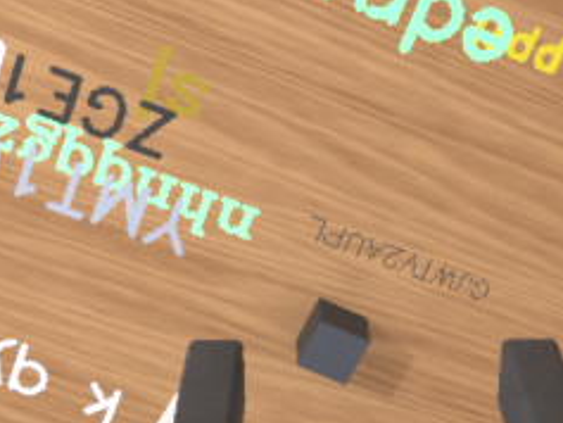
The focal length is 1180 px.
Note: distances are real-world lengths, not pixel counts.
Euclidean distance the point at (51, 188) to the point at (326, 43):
116 mm
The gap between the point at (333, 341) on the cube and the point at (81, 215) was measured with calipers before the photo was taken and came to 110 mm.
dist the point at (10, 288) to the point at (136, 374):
62 mm
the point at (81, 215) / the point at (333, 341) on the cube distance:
110 mm
